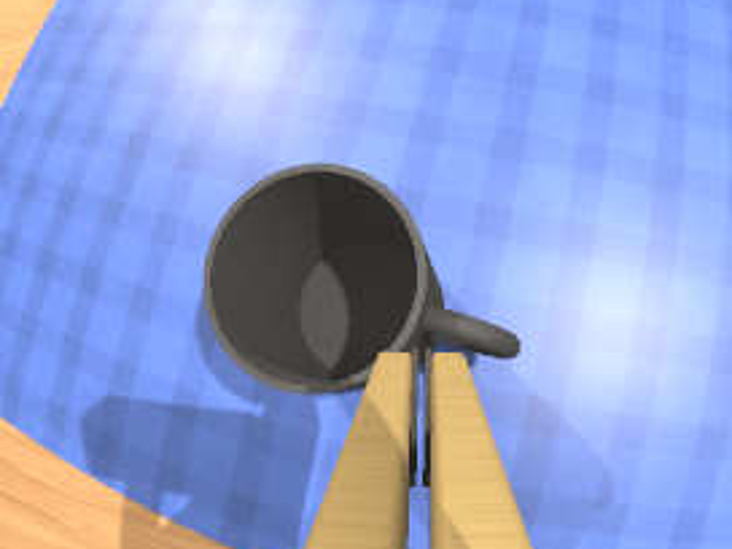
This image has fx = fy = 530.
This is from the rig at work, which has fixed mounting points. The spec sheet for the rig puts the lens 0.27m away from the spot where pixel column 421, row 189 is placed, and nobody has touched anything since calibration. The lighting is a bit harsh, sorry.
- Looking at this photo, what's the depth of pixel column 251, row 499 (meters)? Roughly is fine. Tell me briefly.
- 0.26m.
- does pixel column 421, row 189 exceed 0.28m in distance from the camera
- Nope
